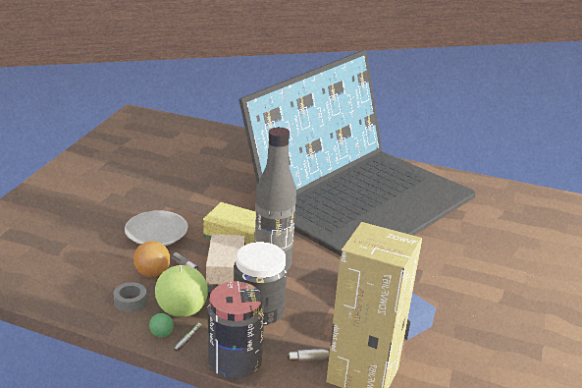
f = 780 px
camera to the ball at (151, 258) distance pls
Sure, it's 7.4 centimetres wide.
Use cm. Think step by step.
True span ≈ 7.4 cm (as stated)
Edge pixels: (133, 258), (169, 258)
Span in the image = 169 - 133 = 36 px
Depth = focal length × true span / span in the image = 780 × 7.4 / 36 = 160.3 cm
